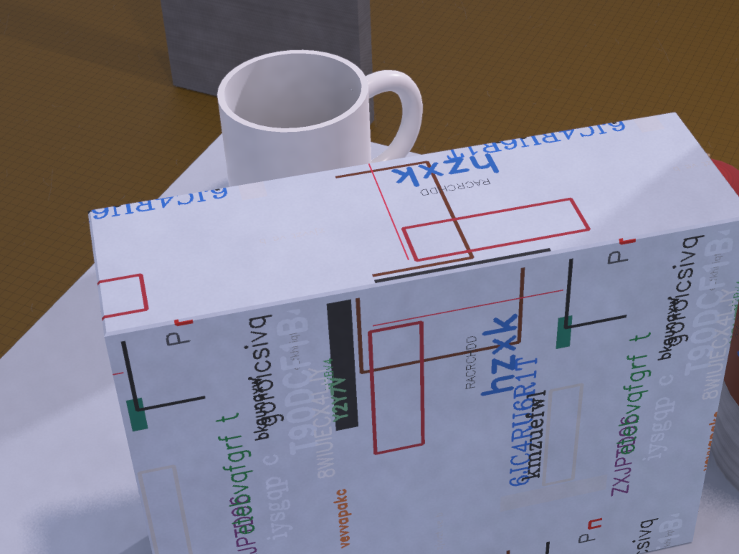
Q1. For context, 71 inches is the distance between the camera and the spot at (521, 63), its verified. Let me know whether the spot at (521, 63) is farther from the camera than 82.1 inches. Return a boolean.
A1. False

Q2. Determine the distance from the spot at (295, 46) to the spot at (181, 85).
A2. 8.1 inches.

